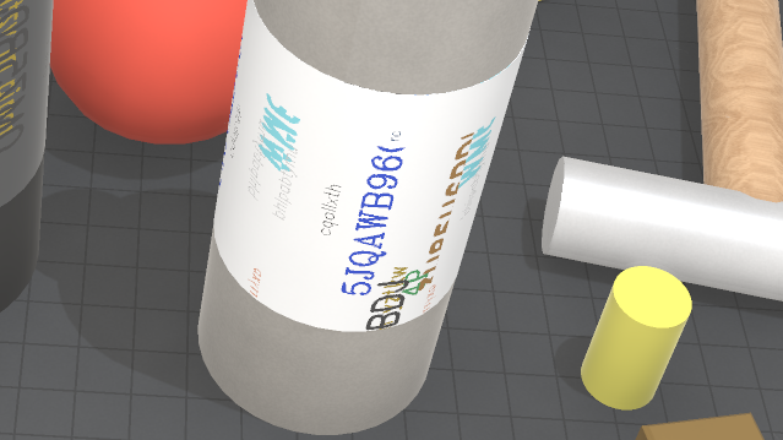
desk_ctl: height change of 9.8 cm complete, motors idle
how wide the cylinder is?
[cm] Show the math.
Distance from the camera ≈ 44.2 cm
Edges: (599, 322), (671, 353)
Size in pixels = sqrt((671 - 599)^2 + (353 - 322)^2) = 78 px
Focal length ≈ 1790 px
Actual size = distance from the camera * size in pixels / focal length = 44.2 * 78 / 1790 = 1.9 cm
